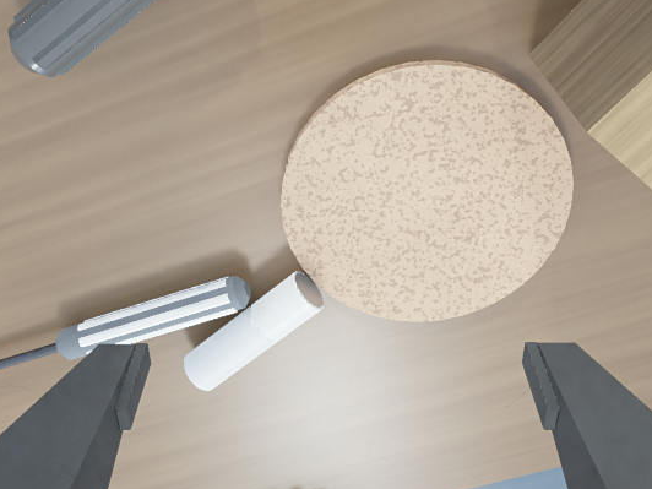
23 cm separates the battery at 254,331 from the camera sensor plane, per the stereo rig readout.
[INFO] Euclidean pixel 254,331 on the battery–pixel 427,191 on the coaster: 6.7 cm.
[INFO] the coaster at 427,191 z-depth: 21.6 cm.
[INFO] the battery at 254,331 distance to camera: 23 cm.
